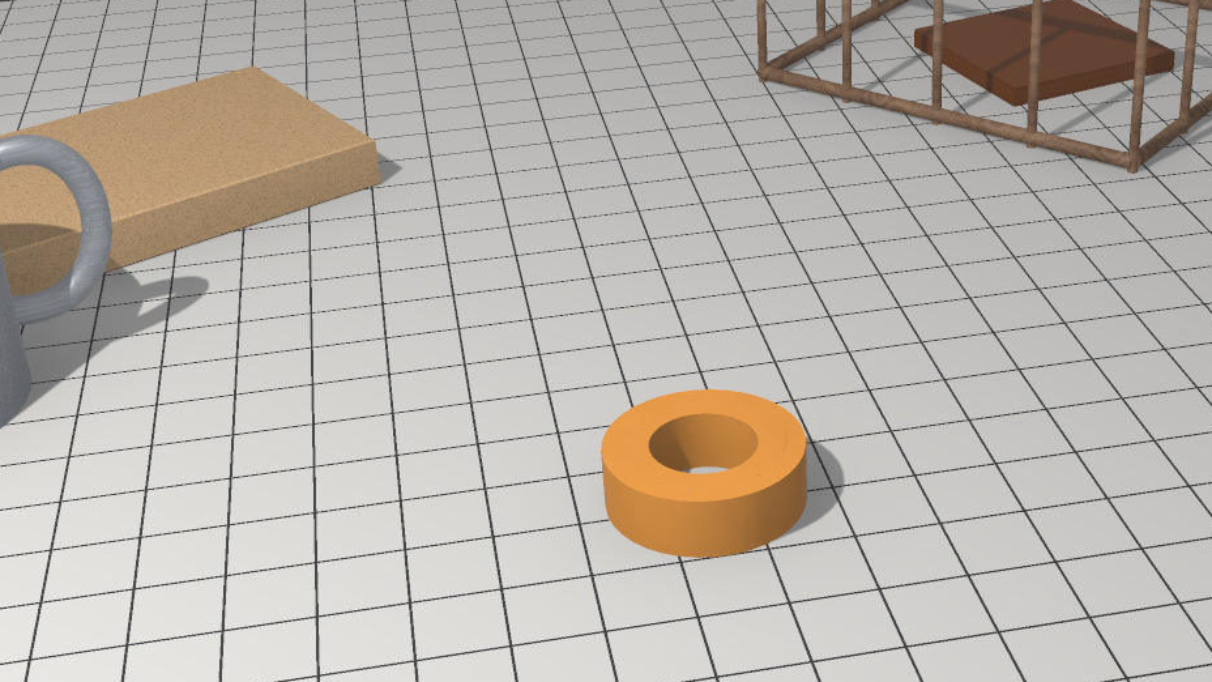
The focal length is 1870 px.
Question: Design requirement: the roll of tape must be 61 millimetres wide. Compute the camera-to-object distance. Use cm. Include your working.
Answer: Real size ≈ 5.8 cm
Opposite edges: (602, 473), (806, 473)
Apparent size = 806 - 602 = 204 px
Distance = focal length × real size / apparent size = 1870 × 5.8 / 204 = 53.2 cm
